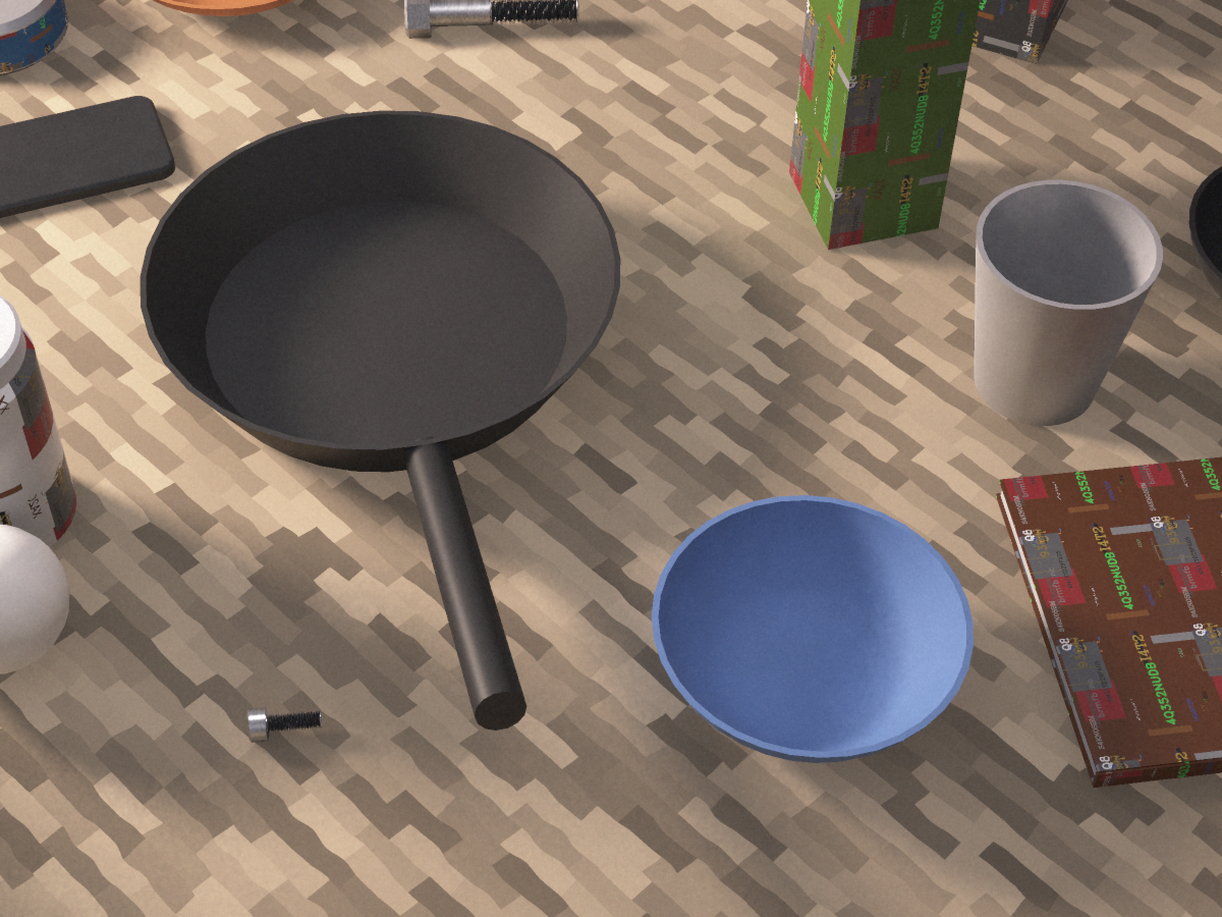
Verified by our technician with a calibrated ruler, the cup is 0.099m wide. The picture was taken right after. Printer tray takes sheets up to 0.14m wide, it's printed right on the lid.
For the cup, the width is 0.099m.
